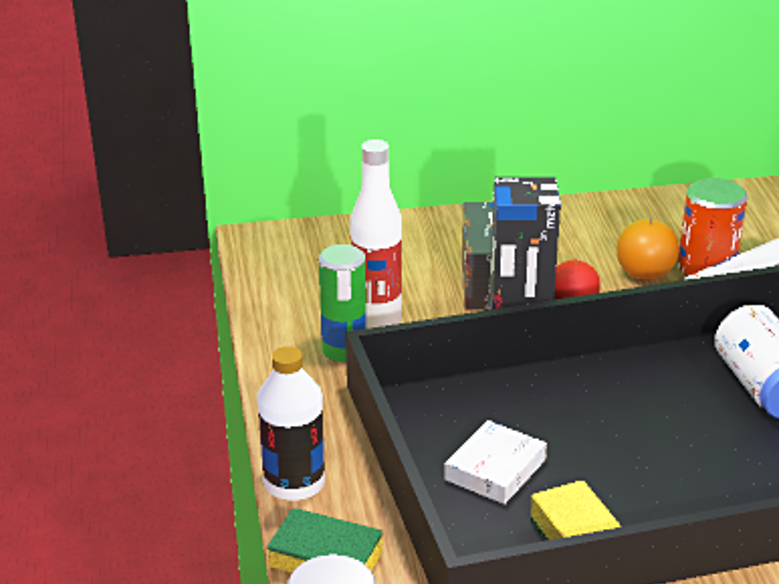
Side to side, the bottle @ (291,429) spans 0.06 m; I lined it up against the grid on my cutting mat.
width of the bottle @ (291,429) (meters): 0.06
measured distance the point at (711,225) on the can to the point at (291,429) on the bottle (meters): 0.61
